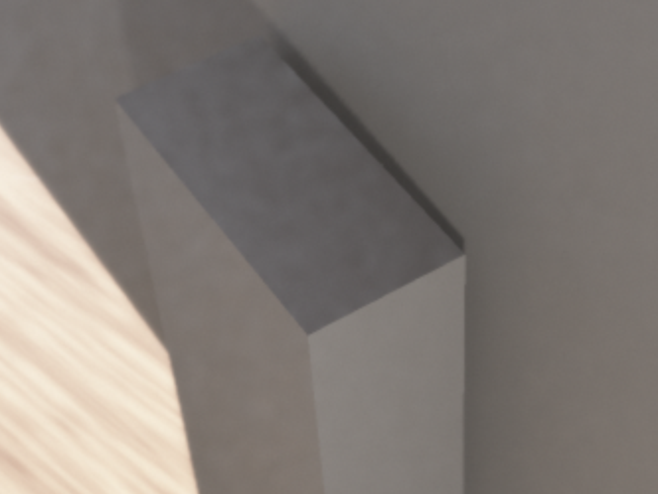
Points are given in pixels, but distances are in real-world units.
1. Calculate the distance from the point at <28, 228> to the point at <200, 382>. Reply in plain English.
Looks like 35.1 centimetres.
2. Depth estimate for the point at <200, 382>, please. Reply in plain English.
It's about 28.1 centimetres away.
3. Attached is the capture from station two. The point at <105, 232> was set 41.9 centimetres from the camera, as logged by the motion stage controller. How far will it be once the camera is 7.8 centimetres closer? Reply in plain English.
Going by the figure you gave, it's 34.1 centimetres.
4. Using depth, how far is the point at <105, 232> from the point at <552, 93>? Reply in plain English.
It comes to 24.6 centimetres.
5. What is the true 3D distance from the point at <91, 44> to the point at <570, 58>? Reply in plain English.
I get 18.9 centimetres.
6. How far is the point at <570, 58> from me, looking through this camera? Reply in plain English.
Depth: 18 centimetres.
